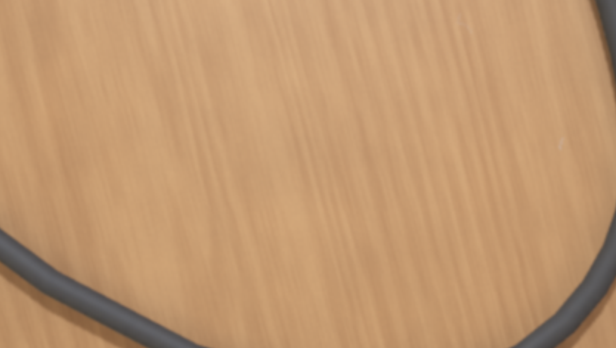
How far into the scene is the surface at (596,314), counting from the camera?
18.4cm
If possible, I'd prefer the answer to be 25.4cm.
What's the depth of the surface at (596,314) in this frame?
18.4cm
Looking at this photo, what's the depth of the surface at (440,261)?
18.6cm
